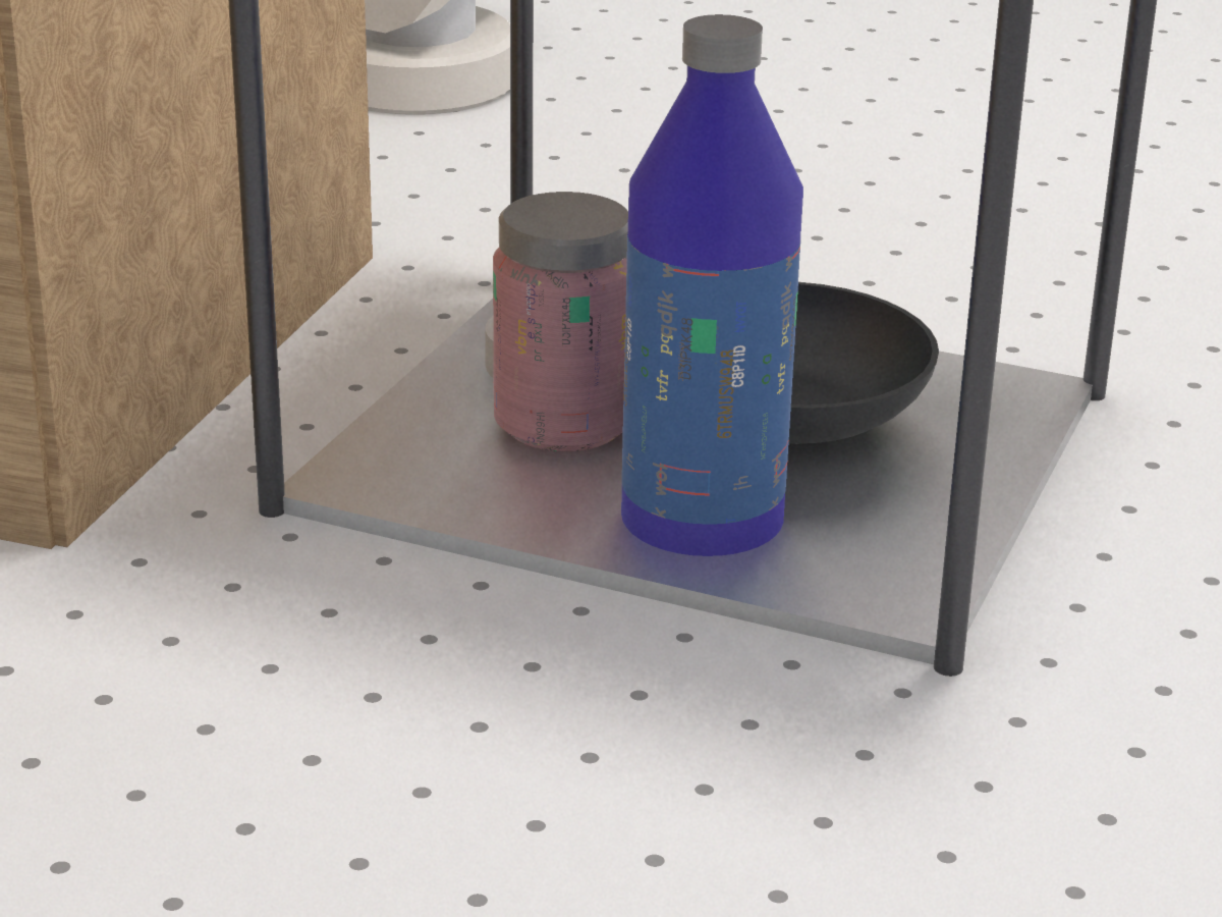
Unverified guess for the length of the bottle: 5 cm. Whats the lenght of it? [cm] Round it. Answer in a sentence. The overall length of the bottle works out to 22 cm.
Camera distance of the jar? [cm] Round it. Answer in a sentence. The distance from the camera to the jar is 100 cm.
